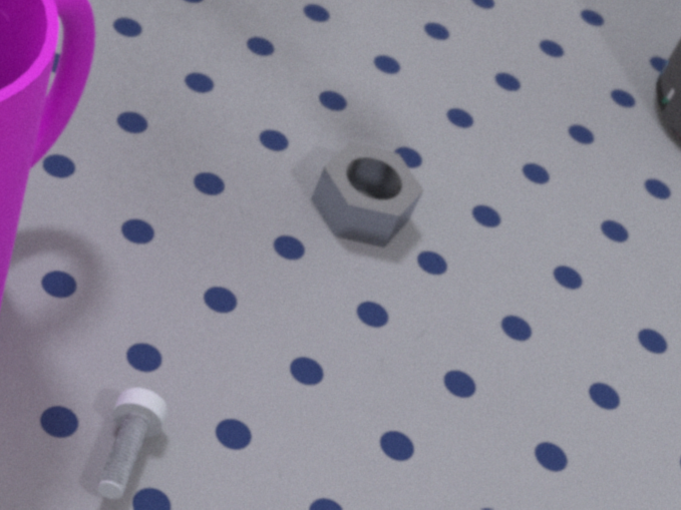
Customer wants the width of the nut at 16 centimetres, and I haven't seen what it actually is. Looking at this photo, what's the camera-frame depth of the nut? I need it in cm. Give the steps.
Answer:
Actual span ≈ 3.5 cm
Edges: (320, 175), (412, 213)
Apparent span = √((412 − 320)² + (213 − 175)²) = 100 px
Focal length ≈ 1480 px
Depth = focal length × actual span ÷ apparent span = 1480 × 3.5 ÷ 100 = 51.8 cm
